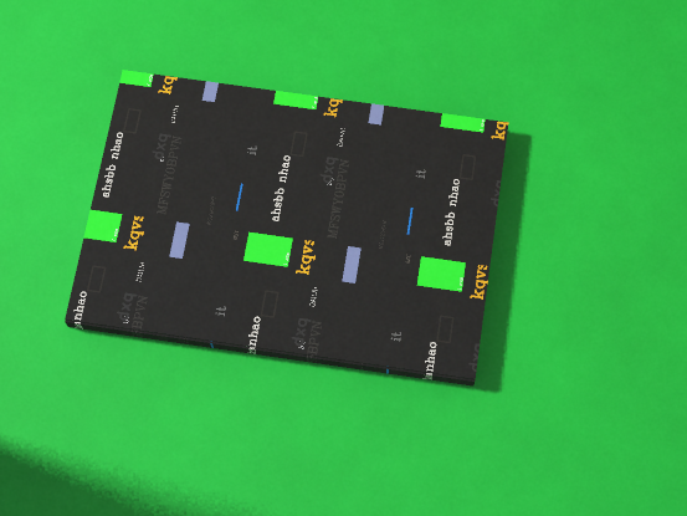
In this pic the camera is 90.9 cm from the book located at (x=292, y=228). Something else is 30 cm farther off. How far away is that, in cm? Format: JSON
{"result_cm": 120.9}

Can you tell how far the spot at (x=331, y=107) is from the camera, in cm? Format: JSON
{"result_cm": 93.6}

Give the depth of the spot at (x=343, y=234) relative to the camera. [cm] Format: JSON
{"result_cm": 90.7}

